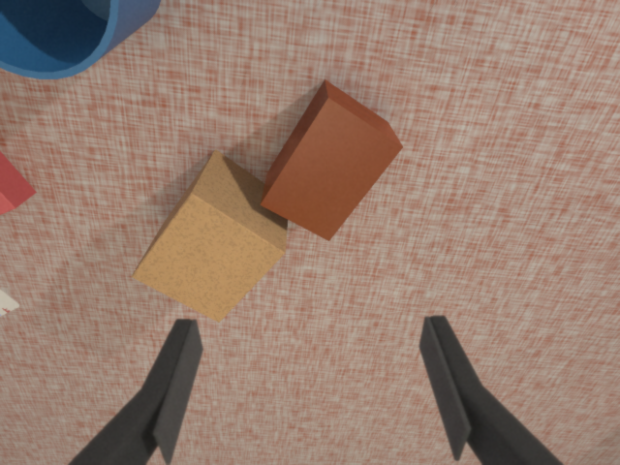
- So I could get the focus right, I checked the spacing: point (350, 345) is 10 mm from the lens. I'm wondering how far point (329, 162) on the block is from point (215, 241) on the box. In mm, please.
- 85 mm.
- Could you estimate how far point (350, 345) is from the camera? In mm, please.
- 10 mm can't be right. It looks like about 392 mm.
